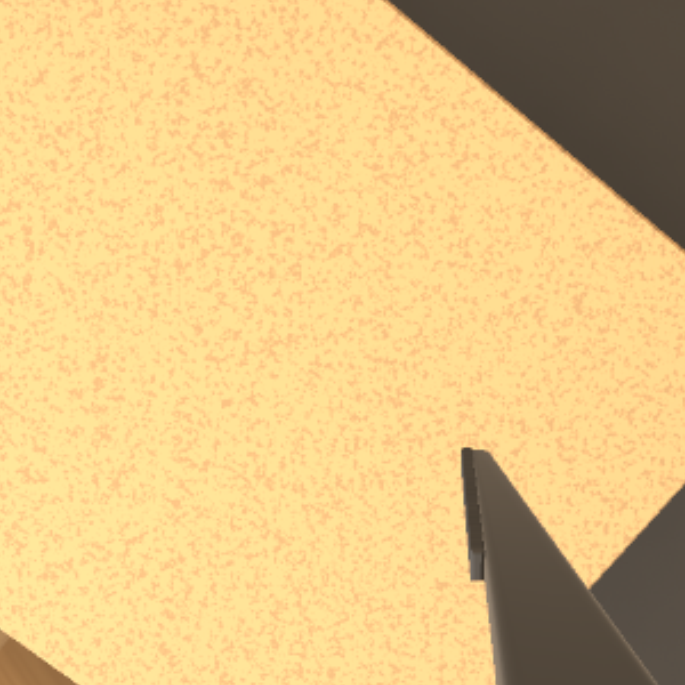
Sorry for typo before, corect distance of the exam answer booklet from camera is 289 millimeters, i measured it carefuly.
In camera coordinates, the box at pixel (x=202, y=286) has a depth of 237 millimeters.
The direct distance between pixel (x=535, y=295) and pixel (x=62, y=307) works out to 112 millimeters.
